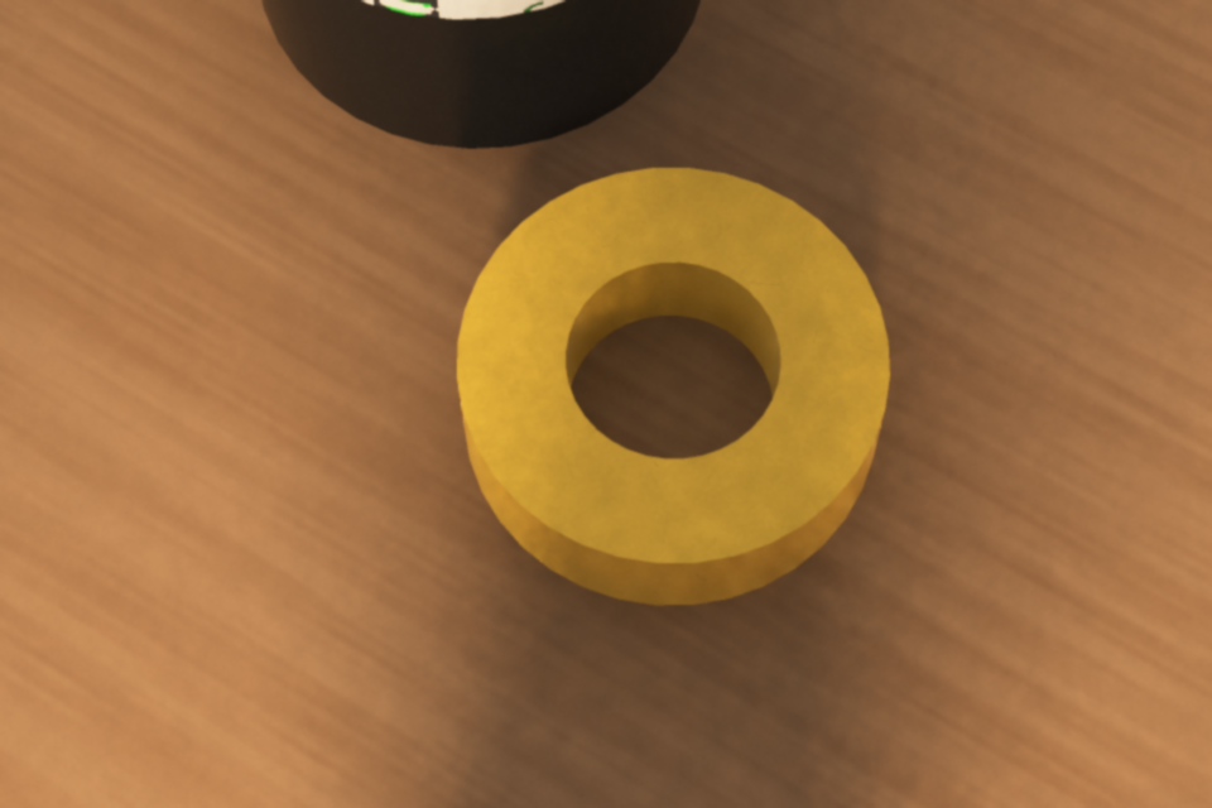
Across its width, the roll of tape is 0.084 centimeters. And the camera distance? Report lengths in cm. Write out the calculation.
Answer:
0.084 centimeters can't be right, so I'll go by the picture.
True size: about 6.3 cm
Edge pixels: (458, 386), (888, 386)
Size in pixels = 888 - 458 = 430 px
Focal length: about 2540 px
Distance = focal length * true size / size in pixels = 2540 * 6.3 / 430 = 37.2 cm
